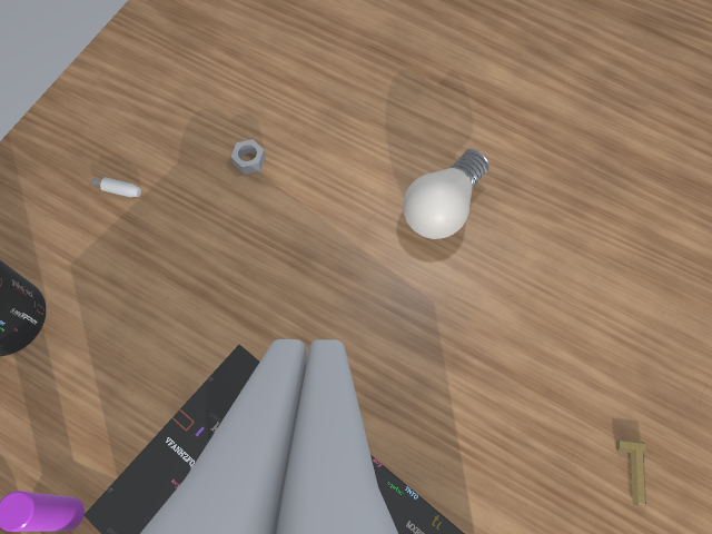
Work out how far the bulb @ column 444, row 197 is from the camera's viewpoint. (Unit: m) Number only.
0.51
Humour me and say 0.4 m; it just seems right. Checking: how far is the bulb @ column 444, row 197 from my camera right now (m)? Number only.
0.51
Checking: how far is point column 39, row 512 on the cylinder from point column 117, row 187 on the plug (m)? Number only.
0.272
